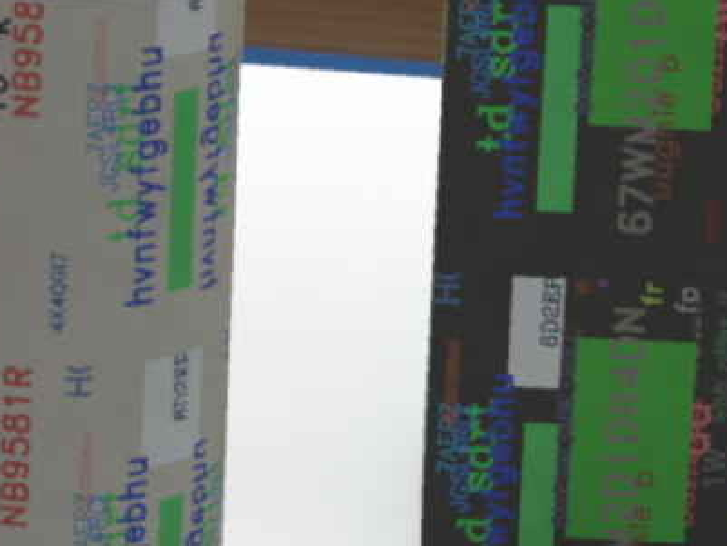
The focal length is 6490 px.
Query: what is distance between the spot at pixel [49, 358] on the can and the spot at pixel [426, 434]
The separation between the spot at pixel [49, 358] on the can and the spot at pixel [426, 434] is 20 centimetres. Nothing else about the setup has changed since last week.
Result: 20 centimetres
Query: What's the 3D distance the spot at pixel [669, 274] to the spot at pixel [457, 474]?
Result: 6.4 centimetres
